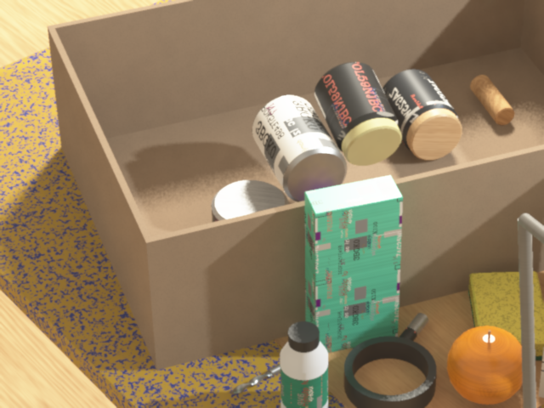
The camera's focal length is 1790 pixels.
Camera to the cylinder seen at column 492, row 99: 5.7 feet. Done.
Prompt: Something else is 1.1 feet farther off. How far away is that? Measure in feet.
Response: That would be 6.8 feet.

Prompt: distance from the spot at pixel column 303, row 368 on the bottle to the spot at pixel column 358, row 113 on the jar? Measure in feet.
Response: It comes to 0.9 feet.

